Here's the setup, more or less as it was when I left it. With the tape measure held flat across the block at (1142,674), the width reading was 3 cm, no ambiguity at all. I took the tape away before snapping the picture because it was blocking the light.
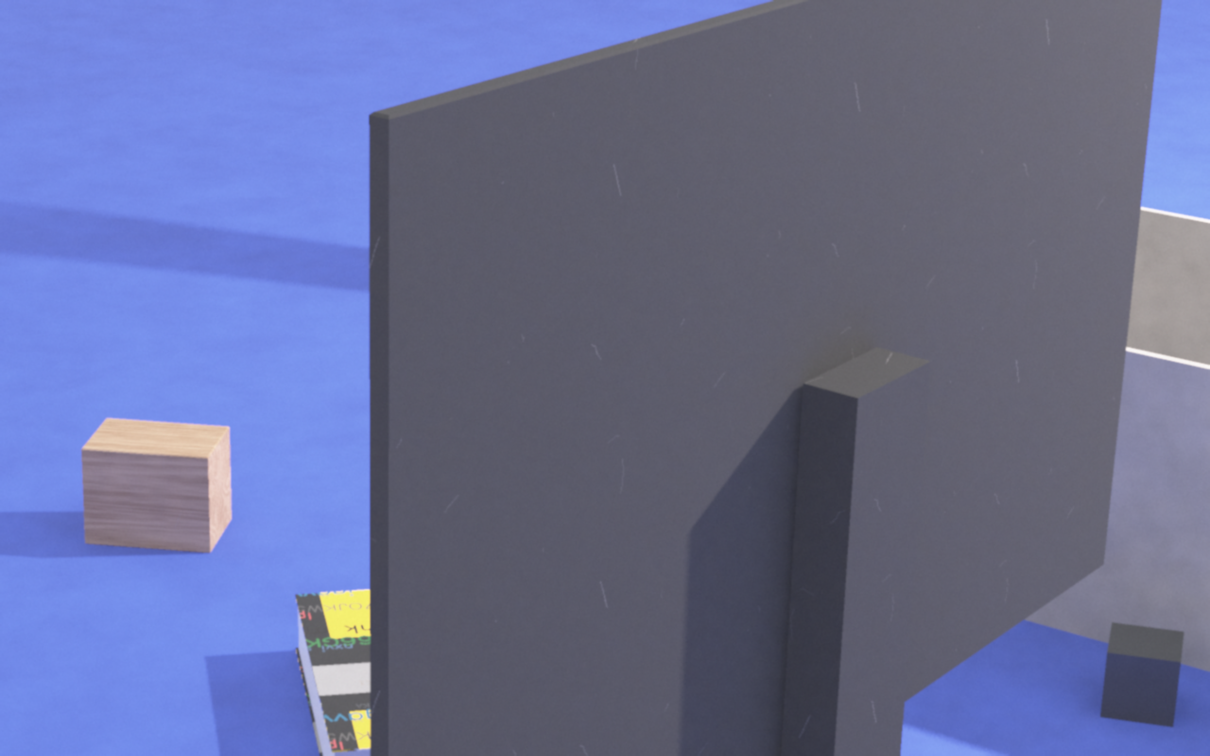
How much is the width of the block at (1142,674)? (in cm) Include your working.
True size = 3.0 cm (given)
So the width is 3.0 cm.
